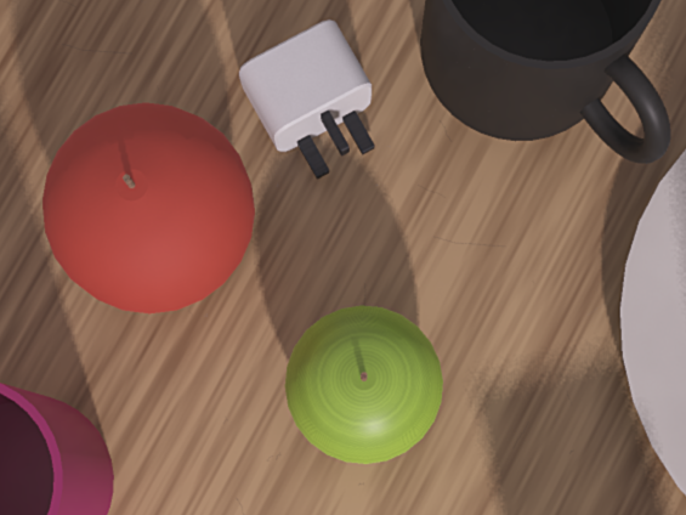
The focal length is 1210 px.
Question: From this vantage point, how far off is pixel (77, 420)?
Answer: 47.3 centimetres

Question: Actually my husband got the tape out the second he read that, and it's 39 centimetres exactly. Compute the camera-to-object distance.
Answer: 39 centimetres

